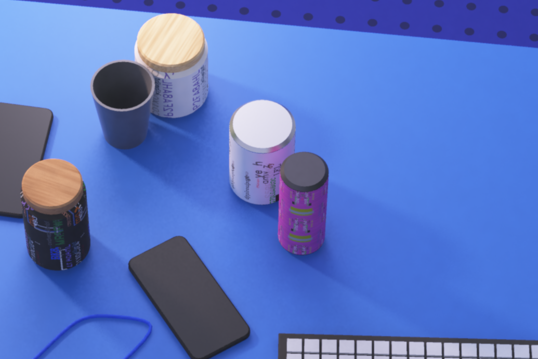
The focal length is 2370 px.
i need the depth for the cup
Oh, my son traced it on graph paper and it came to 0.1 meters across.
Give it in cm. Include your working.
Physical size = 10.0 cm (as stated)
Edges: (96, 112), (152, 96)
Apparent size = sqrt((152 - 96)**2 + (112 - 96)**2) = 58 px
Distance = focal length * physical size / apparent size = 2370 * 10.0 / 58 = 408.6 cm
